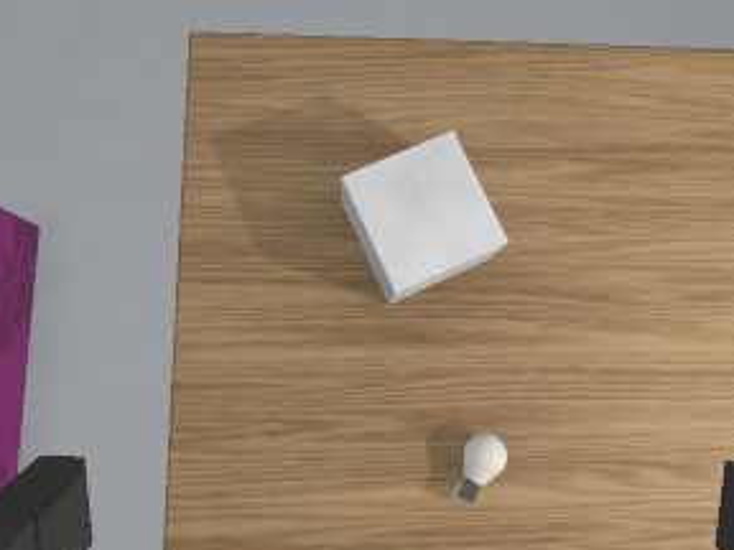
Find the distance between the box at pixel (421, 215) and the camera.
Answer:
roughly 35.9 cm
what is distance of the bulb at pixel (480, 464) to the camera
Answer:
roughly 37.2 cm
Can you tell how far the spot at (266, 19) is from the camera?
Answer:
roughly 107.9 cm
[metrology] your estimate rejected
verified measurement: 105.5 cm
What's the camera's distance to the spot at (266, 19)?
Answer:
105.5 cm
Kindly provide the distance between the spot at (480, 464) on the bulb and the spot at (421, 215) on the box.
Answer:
roughly 13.4 cm
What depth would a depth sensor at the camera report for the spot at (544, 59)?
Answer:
roughly 42.1 cm
